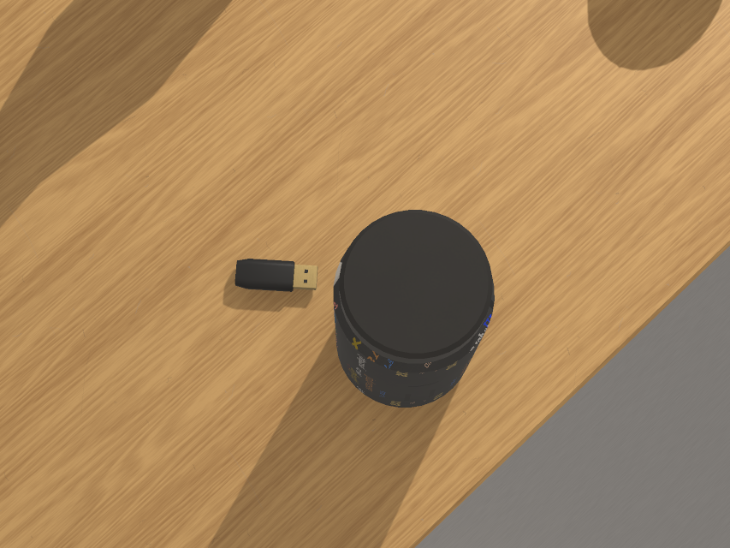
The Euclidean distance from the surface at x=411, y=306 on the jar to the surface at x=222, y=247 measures 17.1 centimetres.
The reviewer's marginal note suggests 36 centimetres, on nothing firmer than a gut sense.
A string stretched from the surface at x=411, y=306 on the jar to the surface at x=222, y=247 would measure 17.1 centimetres.
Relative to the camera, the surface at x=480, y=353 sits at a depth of 64.5 centimetres.
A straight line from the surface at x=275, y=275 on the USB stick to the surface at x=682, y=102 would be 23.9 centimetres long.
